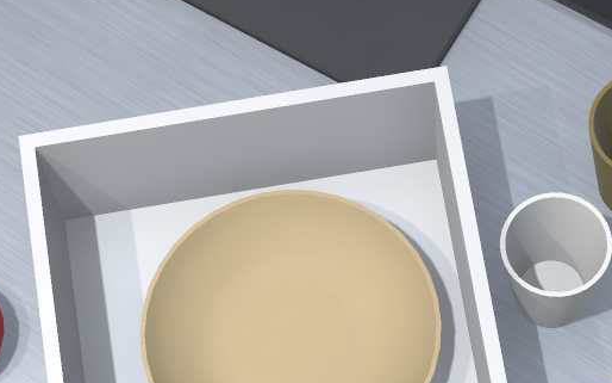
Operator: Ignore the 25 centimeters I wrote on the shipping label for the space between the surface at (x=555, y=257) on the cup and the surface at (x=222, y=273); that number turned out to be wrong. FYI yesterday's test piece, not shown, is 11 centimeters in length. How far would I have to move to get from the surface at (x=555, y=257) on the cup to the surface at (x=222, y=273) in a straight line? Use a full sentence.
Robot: Measured point to point, the surface at (x=555, y=257) on the cup and the surface at (x=222, y=273) are 21 centimeters apart.
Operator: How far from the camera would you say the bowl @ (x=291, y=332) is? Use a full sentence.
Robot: Relative to the camera, the bowl @ (x=291, y=332) sits at a depth of 151 centimeters.
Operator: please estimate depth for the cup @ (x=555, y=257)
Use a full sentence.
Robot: The distance between the lens and the cup @ (x=555, y=257) is 151 centimeters.
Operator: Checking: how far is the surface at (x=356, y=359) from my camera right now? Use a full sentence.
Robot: The depth of the surface at (x=356, y=359) is 150 centimeters.
